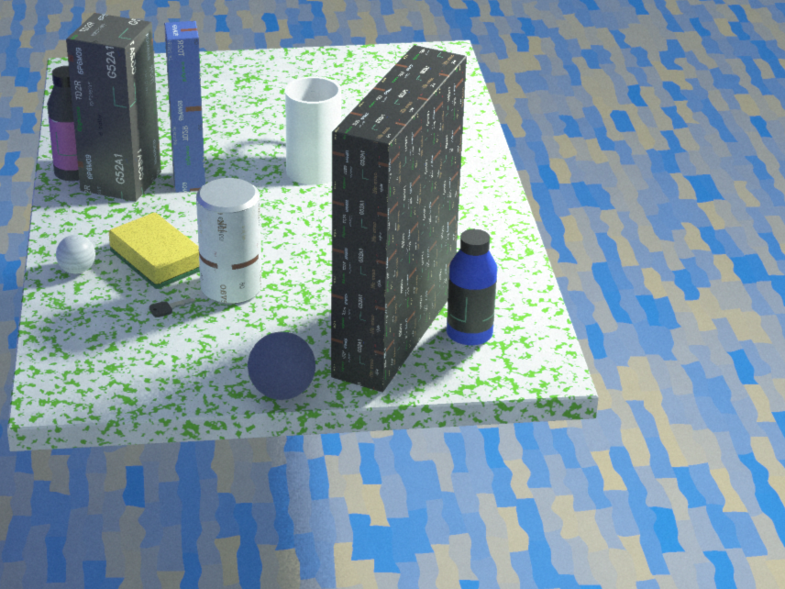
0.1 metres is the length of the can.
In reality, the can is 0.05 metres wide.
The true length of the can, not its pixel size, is 0.1 metres.
